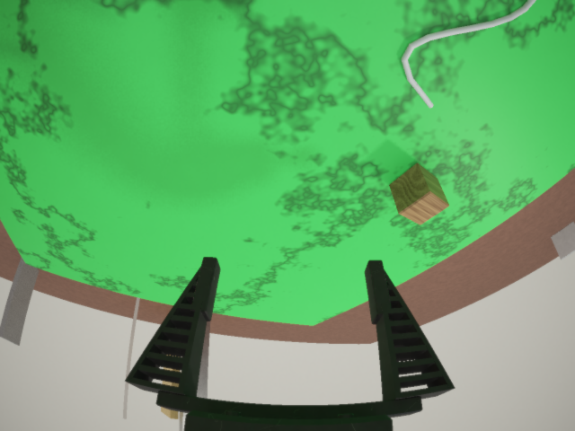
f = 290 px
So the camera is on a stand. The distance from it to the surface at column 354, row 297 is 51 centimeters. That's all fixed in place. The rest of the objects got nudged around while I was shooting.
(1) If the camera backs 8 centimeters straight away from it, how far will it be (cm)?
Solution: 59
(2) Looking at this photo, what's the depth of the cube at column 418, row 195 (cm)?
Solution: 22.5
